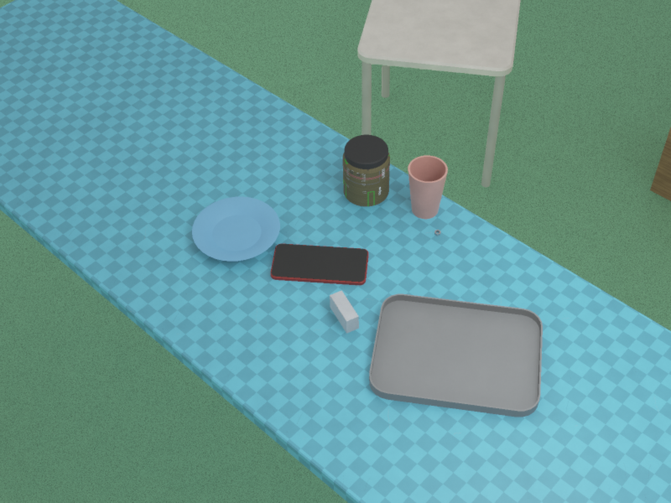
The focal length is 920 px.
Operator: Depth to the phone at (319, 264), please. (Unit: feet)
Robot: 5 ft
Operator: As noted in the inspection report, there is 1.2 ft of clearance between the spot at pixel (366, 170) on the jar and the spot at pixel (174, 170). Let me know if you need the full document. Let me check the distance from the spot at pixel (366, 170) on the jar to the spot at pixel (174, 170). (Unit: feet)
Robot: 1.2 ft
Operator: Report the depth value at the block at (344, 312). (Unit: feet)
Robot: 4.6 ft
